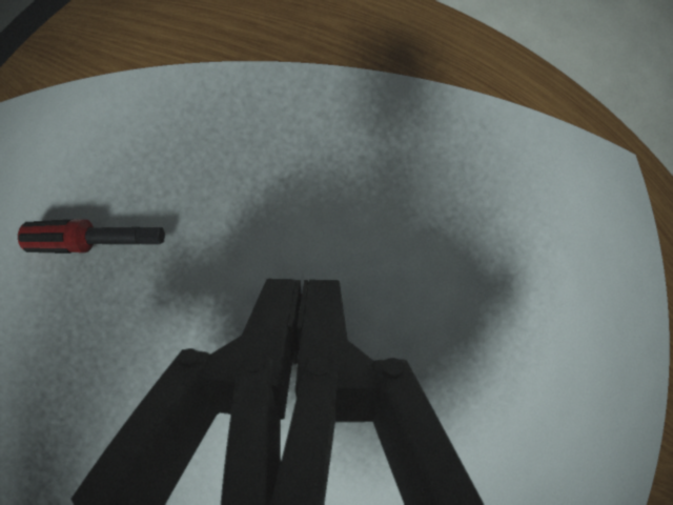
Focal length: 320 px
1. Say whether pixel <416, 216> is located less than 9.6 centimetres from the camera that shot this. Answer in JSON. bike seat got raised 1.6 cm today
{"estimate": false}
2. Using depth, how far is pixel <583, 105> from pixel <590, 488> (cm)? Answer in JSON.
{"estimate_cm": 22.5}
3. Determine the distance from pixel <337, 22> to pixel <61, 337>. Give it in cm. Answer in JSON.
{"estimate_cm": 21.3}
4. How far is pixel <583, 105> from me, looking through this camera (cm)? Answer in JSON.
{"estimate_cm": 15.1}
